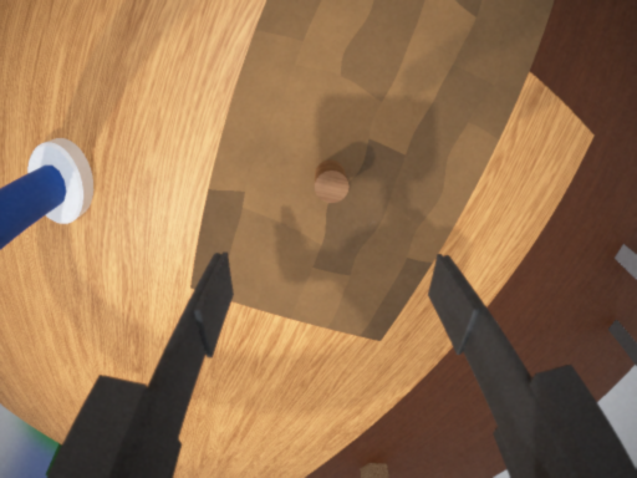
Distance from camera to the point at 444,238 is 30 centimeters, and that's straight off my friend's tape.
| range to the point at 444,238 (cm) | 30 |
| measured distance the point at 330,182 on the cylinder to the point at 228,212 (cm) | 11 |
